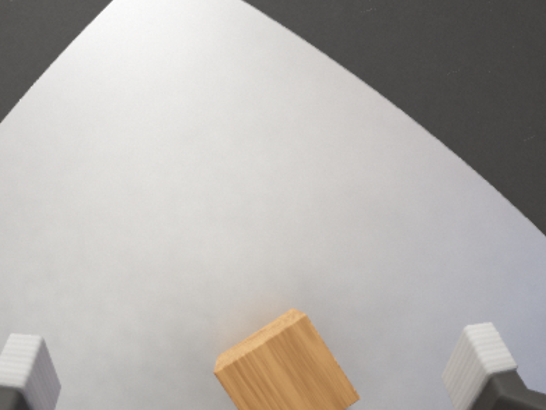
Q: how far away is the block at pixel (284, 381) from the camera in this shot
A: 16.1 cm.
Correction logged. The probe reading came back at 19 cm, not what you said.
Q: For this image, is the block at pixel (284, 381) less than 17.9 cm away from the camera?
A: No.
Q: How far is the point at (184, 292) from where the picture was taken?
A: 24 cm.
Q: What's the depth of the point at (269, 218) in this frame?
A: 25 cm.
